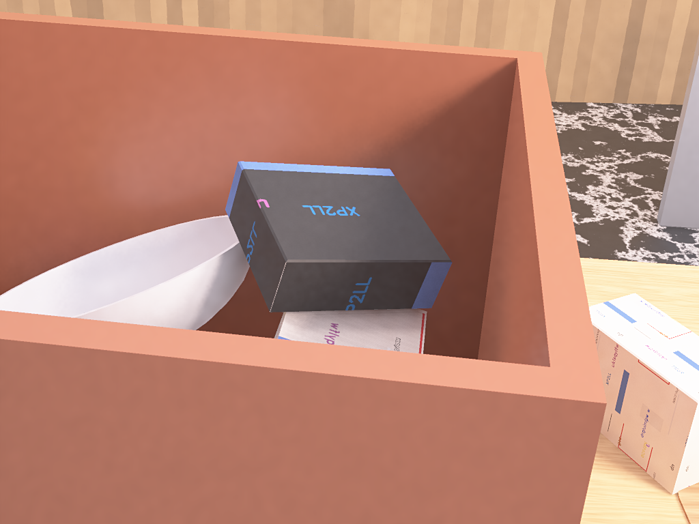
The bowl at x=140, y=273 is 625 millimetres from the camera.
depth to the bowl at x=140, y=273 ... 625 millimetres
